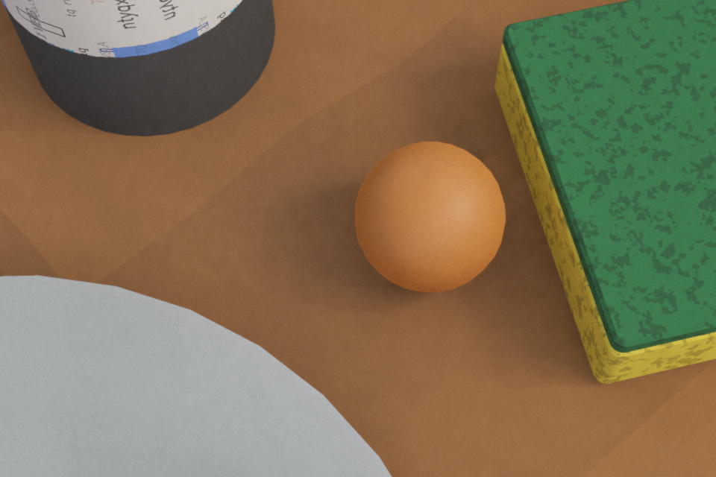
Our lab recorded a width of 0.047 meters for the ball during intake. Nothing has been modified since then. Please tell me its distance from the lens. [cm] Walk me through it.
Real size = 4.7 cm (as stated)
Endpoints: (355, 216), (505, 216)
Size in the image = 505 - 355 = 150 px
Focal length ≈ 1150 px
Depth = focal length × real size / size in the image = 1150 × 4.7 / 150 = 36.0 cm
